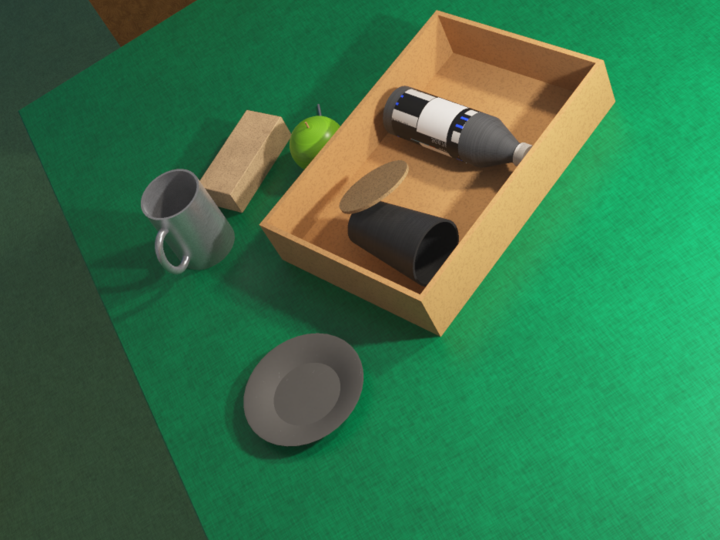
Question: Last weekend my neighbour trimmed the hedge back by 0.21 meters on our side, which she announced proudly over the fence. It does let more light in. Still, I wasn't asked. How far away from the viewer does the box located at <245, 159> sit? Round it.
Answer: I'd say 1.7 meters.

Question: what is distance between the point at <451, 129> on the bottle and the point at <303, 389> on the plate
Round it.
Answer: I get 0.4 meters.

